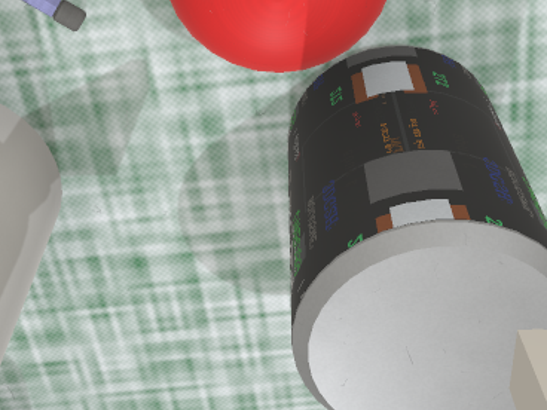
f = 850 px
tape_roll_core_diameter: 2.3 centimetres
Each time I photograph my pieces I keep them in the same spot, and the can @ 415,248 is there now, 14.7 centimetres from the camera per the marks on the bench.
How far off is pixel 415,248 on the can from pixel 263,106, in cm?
8.7 centimetres
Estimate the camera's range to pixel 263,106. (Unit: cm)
22.3 centimetres
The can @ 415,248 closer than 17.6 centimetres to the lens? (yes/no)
Yes
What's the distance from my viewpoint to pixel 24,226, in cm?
20.6 centimetres
